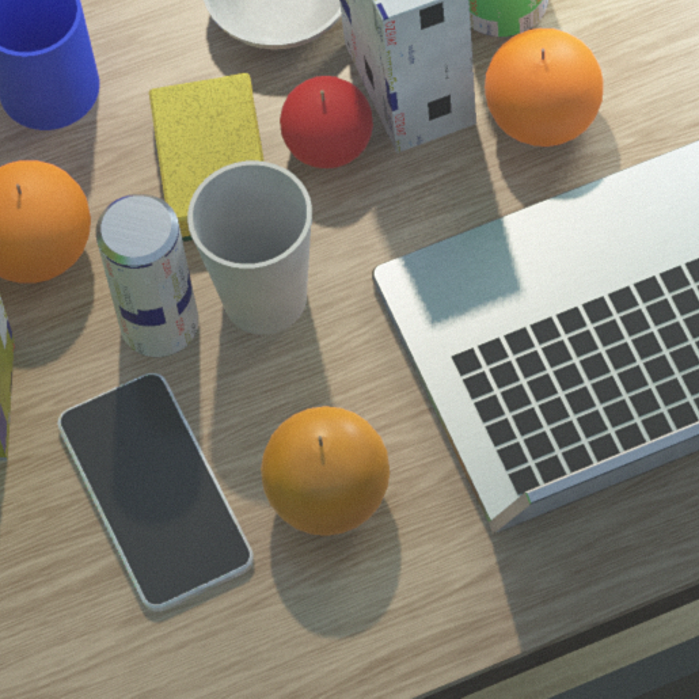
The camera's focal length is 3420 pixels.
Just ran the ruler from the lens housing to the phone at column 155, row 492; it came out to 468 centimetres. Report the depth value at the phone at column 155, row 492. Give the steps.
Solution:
Depth = 468.0 cm (from the question)
There's nothing to calculate: the depth is 468.0 cm.
